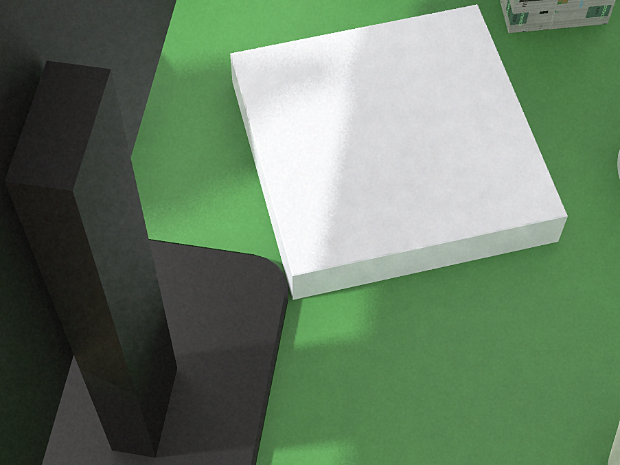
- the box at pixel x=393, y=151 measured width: 0.17 m.
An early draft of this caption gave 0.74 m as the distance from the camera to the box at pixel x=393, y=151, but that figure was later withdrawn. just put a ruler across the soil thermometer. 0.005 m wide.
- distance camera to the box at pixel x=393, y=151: 0.718 m.
